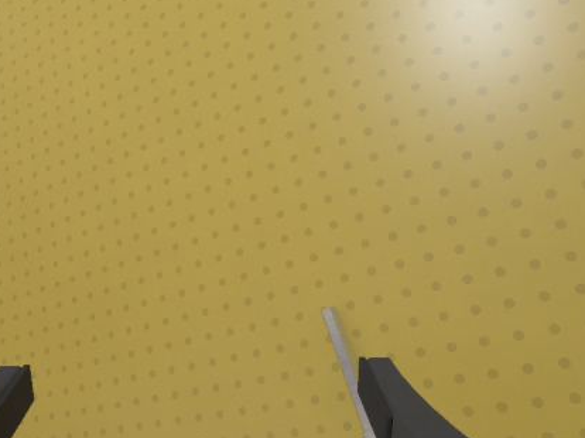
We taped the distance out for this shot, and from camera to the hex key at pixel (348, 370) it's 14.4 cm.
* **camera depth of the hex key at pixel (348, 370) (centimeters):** 14.4
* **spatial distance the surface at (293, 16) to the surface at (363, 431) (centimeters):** 12.4
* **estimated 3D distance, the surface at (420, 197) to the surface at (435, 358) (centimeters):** 4.2
